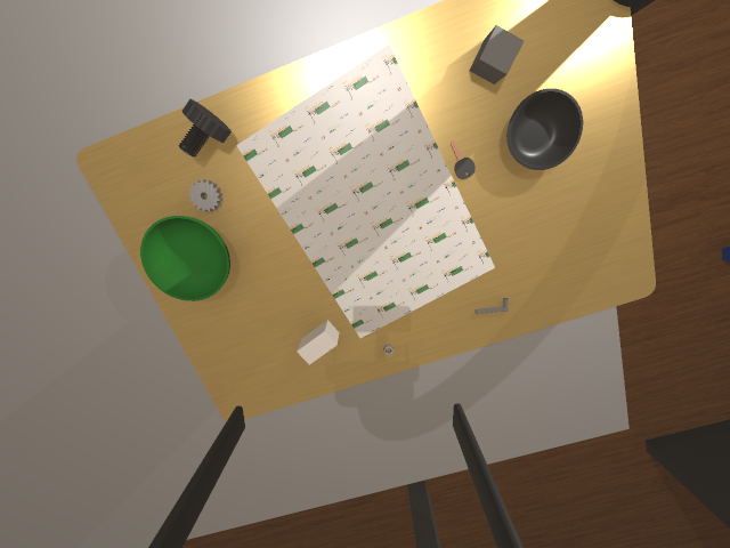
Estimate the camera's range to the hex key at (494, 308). 42.2 cm.
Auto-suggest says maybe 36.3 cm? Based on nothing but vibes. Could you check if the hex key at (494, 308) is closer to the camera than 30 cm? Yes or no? No.
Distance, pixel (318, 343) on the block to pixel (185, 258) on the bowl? 20.8 cm.
